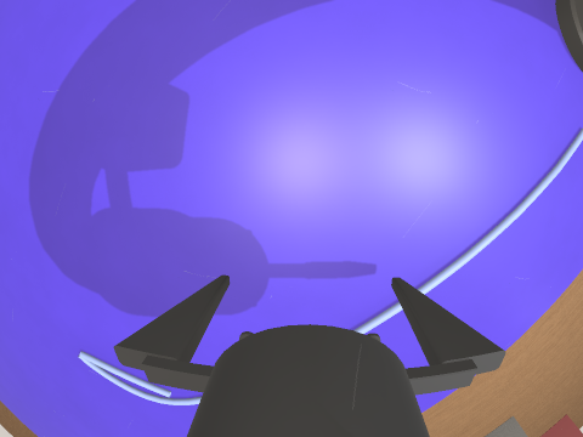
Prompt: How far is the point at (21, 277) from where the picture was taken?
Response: About 0.174m

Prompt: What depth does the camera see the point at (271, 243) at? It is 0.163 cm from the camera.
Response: 0.163 cm can't be right. It looks like about 0.163m.

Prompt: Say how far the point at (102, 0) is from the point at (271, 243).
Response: About 0.195m

